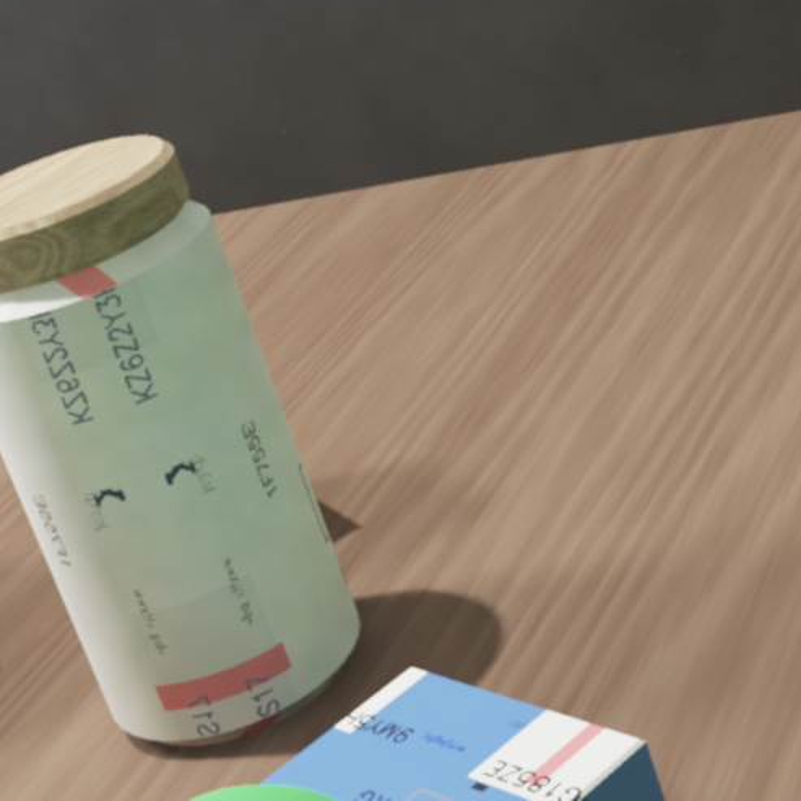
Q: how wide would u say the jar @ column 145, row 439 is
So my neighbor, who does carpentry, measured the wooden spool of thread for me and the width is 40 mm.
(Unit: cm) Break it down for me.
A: Distance from the camera ≈ 48.2 cm
Edge pixels: (20, 497), (275, 395)
Apparent span = √((275 − 20)² + (497 − 395)²) = 275 px
Focal length ≈ 1990 px
Actual span = distance from the camera × apparent span / focal length = 48.2 × 275 / 1990 = 6.7 cm
